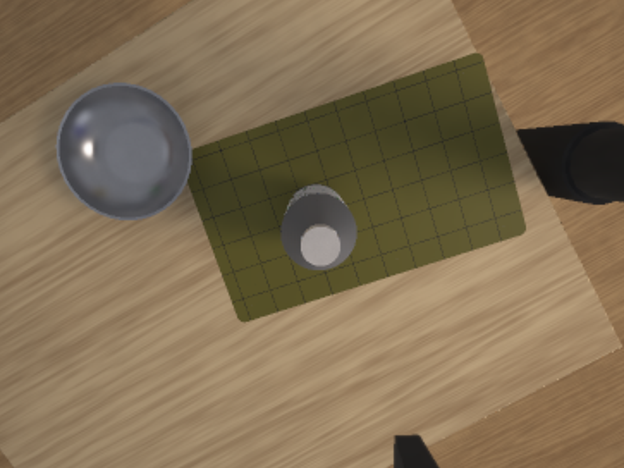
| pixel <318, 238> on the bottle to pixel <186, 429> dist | 376mm. |
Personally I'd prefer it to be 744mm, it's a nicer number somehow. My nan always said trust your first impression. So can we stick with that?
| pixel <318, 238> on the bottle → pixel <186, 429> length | 376mm. |
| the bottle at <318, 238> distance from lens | 371mm. |
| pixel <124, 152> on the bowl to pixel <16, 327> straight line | 252mm. |
